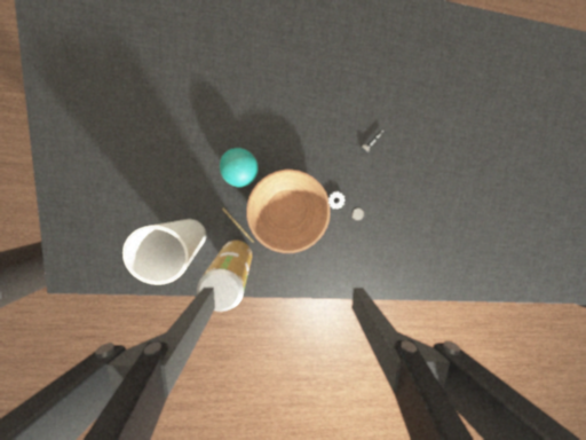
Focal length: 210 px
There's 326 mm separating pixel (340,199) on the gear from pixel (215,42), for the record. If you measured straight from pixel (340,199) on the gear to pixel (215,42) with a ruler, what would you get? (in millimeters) 326 mm
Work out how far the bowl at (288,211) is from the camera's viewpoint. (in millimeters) 385 mm
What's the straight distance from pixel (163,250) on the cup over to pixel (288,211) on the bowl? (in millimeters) 215 mm
